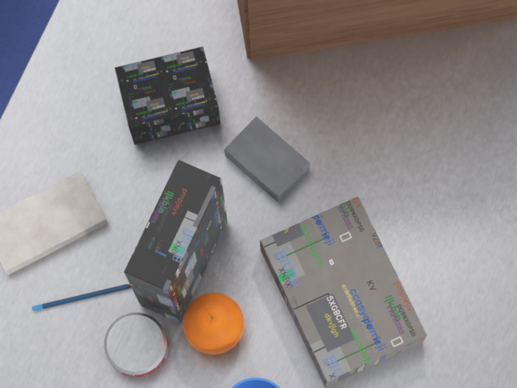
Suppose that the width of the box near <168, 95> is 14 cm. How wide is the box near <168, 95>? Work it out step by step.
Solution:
Real size ≈ 14.0 cm (your figure)
So the width is 14.0 cm.
